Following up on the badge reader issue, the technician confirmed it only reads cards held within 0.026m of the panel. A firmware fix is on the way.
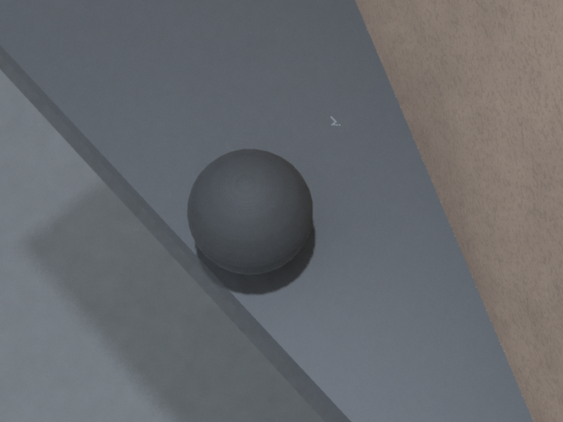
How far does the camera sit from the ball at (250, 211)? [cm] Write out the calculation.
Real size ≈ 3.8 cm
Edges: (187, 211), (312, 211)
Size in pixels = 312 − 187 = 125 px
Focal length ≈ 930 px
Depth = focal length × real size ÷ size in pixels = 930 × 3.8 ÷ 125 = 28.3 cm
